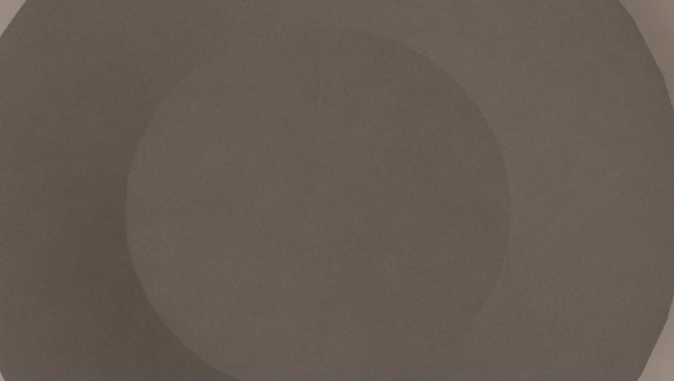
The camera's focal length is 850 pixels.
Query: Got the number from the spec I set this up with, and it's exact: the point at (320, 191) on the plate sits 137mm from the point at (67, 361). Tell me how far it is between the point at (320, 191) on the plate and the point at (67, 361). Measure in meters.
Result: 0.137 m.
